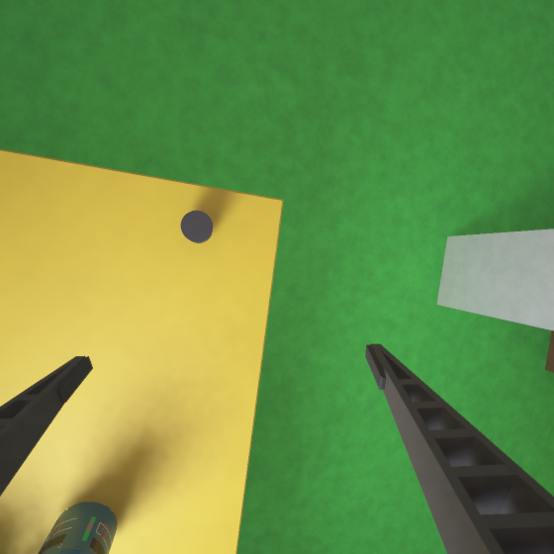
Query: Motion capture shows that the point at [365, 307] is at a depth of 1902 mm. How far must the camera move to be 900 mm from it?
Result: That would be 1002 mm.
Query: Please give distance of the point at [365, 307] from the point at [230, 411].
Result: I get 1517 mm.
